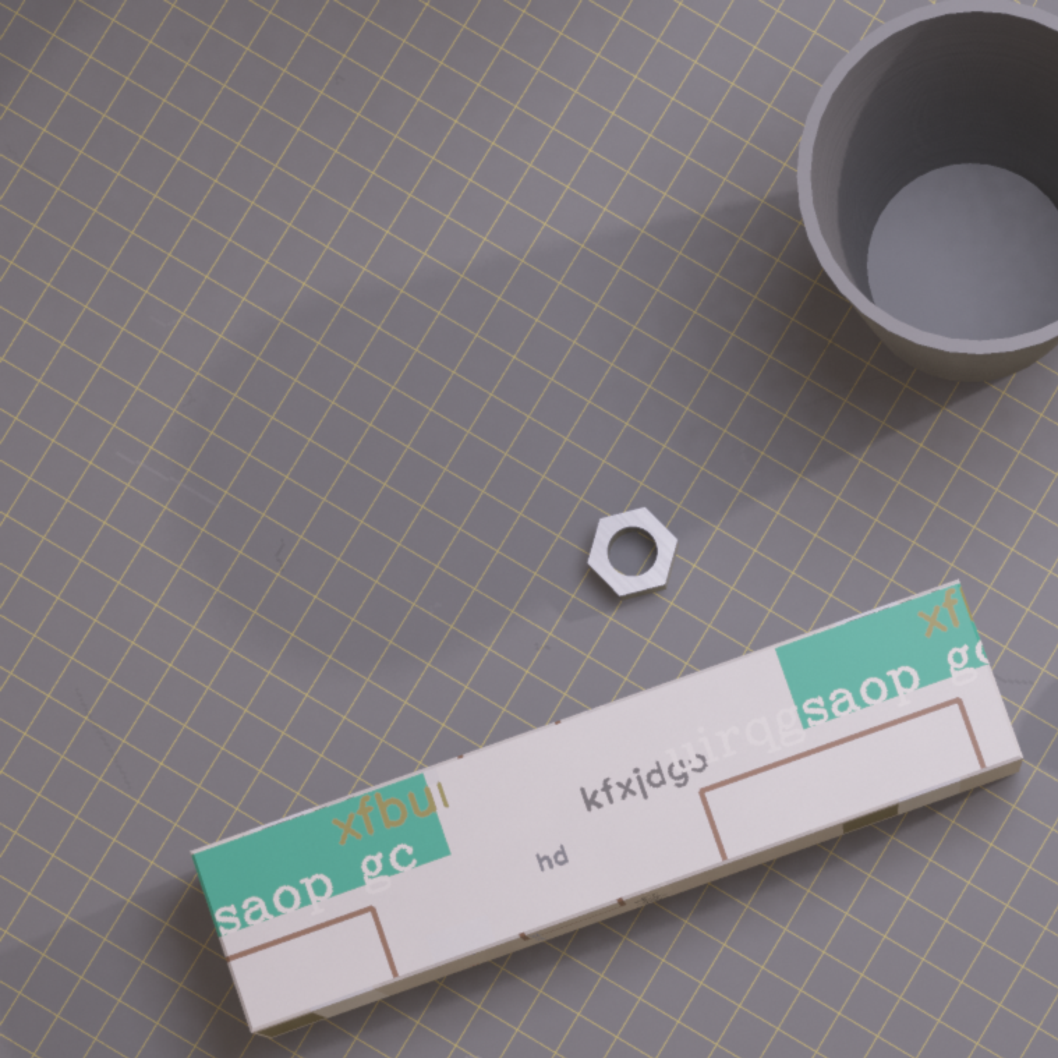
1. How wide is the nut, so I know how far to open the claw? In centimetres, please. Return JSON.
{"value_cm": 2.3}
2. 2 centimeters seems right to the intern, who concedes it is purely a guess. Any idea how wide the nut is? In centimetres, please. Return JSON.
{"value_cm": 2.3}
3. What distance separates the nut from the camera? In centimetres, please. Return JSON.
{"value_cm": 119.3}
